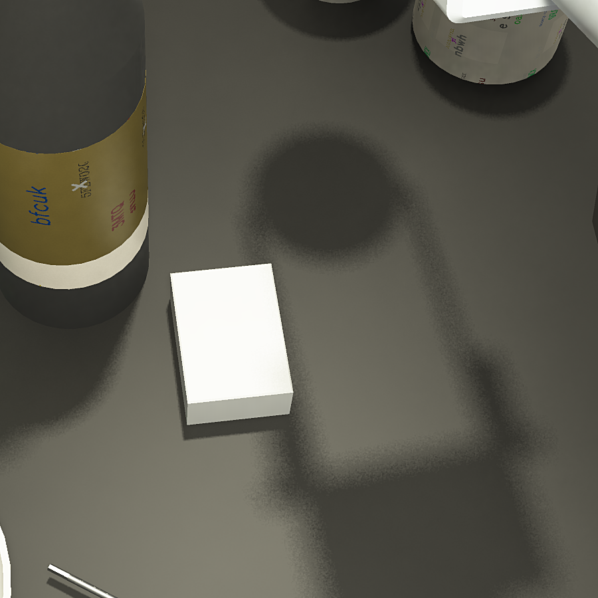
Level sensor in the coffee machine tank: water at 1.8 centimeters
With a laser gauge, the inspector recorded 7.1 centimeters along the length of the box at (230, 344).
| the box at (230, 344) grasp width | 4.9 centimeters. |
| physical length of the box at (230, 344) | 7.1 centimeters. |
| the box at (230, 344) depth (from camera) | 67.1 centimeters. |
